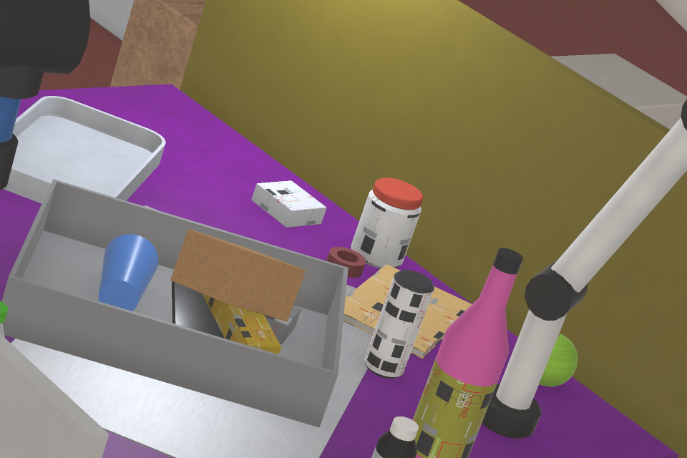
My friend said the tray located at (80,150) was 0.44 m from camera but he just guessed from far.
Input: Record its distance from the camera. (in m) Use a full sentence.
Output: Along the camera's viewing axis, the tray located at (80,150) is 2.91 m out.
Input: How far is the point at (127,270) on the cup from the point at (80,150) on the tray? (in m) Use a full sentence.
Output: The distance from the point at (127,270) on the cup to the point at (80,150) on the tray is 0.48 m.
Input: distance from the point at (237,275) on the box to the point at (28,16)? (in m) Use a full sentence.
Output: From the point at (237,275) on the box to the point at (28,16) it is 0.51 m.
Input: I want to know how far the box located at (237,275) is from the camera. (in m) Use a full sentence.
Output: Relative to the camera, the box located at (237,275) sits at a depth of 2.42 m.
